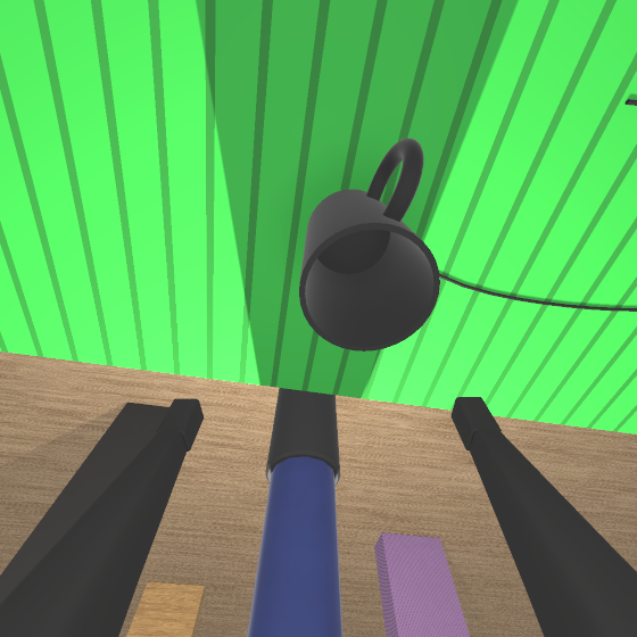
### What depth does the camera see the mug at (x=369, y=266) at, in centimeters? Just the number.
26

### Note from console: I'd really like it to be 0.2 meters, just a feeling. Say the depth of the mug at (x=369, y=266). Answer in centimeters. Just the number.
26

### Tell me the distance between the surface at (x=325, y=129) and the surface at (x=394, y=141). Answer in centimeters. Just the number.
4.8

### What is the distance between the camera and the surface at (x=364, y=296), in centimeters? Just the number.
22.3

